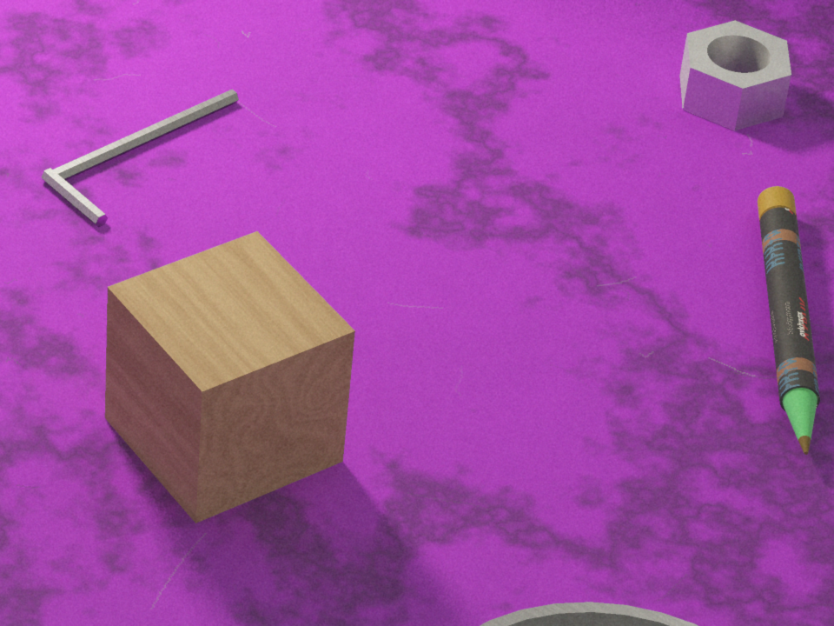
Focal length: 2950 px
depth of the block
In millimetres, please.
766
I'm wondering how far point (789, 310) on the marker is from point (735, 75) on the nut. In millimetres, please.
107
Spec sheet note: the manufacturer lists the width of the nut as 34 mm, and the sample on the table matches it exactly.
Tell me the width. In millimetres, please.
34
